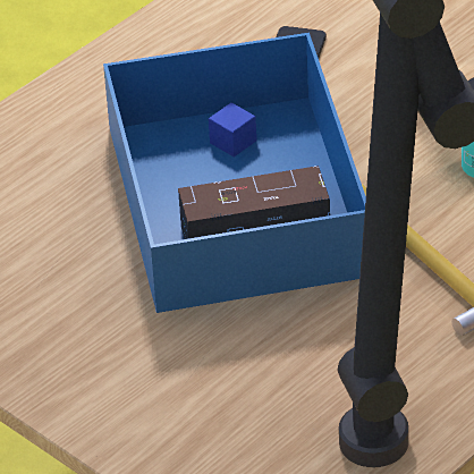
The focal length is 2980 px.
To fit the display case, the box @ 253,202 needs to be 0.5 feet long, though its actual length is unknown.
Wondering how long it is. 0.7 feet.
